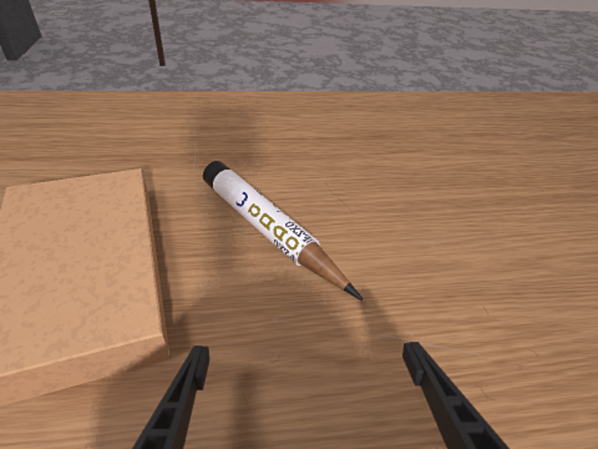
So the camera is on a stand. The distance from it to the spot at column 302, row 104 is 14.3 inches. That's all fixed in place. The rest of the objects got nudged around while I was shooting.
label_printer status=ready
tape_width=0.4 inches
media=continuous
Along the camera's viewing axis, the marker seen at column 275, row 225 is 8.4 inches out.
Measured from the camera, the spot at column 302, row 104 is 14.3 inches away.
